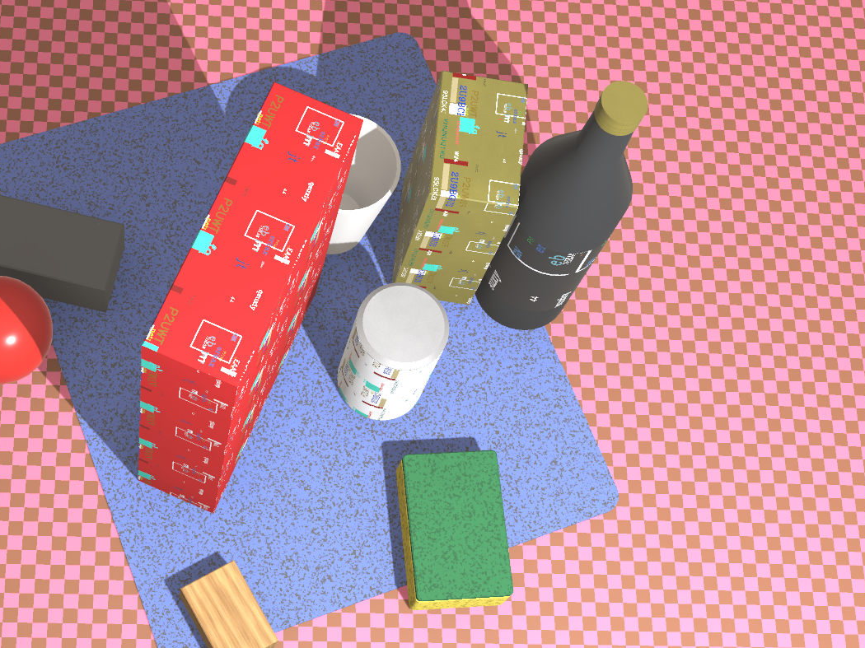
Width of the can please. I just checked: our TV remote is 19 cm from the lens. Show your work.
Distance from the camera ≈ 118.3 cm
Edges: (351, 331), (432, 371)
Apparent size = √((432 − 351)² + (371 − 331)²) = 90 px
Focal length ≈ 1690 px
Real size = distance from the camera × apparent size / focal length = 118.3 × 90 / 1690 = 6.3 cm
